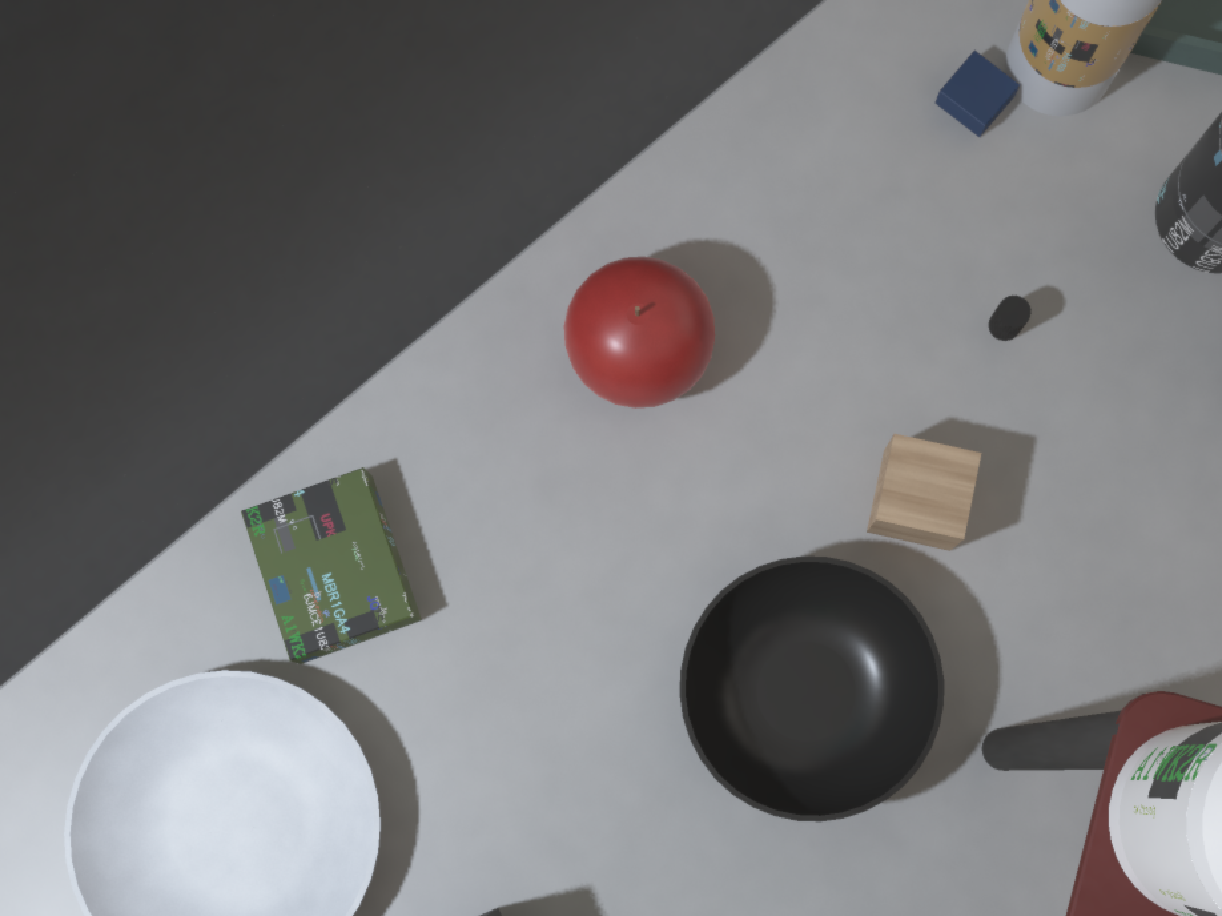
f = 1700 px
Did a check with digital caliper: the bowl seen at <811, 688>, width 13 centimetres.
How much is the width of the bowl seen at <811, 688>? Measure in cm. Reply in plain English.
That's given as 13 centimetres.
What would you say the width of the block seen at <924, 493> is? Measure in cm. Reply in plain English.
4.8 centimetres
